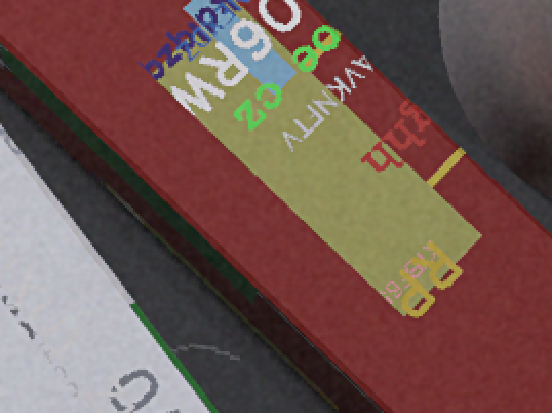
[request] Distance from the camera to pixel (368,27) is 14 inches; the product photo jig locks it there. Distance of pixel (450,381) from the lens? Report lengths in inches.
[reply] ~12.4 inches.
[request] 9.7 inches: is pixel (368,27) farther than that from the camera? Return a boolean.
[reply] True
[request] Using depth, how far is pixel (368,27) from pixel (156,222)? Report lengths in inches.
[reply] ~1.6 inches.
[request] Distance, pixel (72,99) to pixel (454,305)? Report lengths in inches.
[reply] ~1.9 inches.
